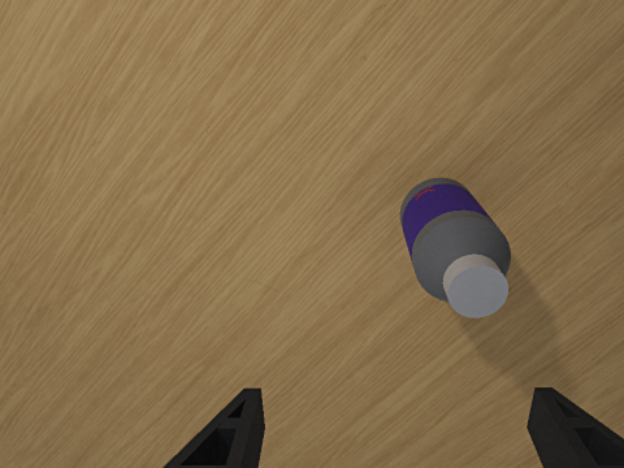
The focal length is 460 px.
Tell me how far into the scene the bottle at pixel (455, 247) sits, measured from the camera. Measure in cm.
About 23.8 cm from the camera.
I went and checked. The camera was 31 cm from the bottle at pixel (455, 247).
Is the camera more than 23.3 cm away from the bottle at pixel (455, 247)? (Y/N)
Y
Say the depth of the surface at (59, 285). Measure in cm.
Depth: 48.9 cm.
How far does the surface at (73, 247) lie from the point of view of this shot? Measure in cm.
The camera is 47.1 cm from the surface at (73, 247).
